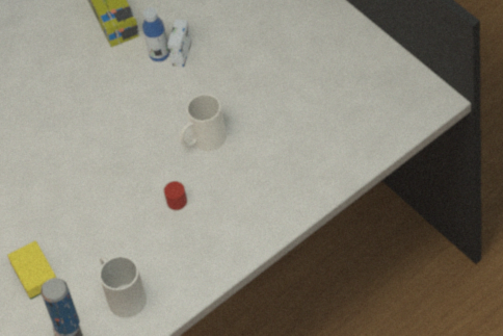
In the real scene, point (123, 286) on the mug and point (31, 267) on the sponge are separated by 0.19 meters, point to point.
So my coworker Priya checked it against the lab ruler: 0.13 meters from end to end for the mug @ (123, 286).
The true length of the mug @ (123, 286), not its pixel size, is 0.13 meters.
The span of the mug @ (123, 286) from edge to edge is 0.08 meters.
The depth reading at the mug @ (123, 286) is 3.79 meters.
